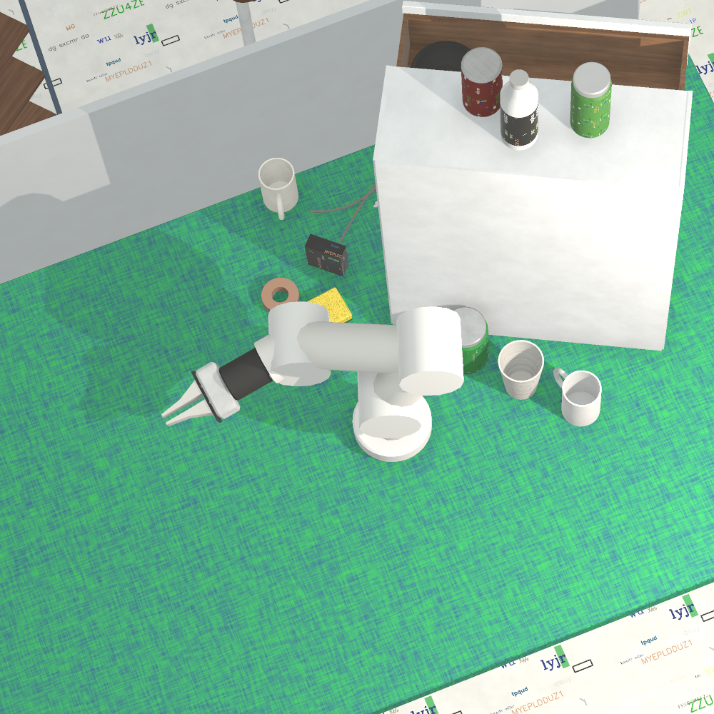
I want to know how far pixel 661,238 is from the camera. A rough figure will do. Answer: Roughly 4.4 m
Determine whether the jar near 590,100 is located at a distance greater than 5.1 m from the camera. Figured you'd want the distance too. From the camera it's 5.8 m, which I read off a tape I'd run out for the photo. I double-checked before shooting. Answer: Yes
